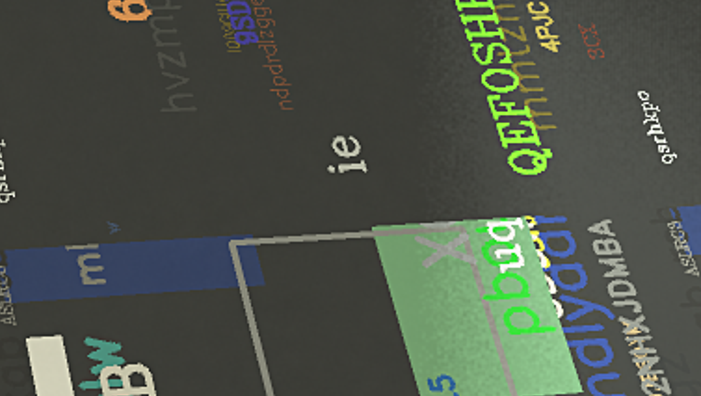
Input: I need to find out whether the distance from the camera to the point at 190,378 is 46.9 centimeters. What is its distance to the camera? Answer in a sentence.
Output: Along the camera's viewing axis, the point at 190,378 is 34.6 centimeters out.
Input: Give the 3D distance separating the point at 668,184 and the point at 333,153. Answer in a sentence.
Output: The Euclidean distance from the point at 668,184 to the point at 333,153 measures 4.7 centimeters.
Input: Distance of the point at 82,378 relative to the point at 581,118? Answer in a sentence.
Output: Taking depth into account, the point at 581,118 and the point at 82,378 are 8.6 centimeters apart.
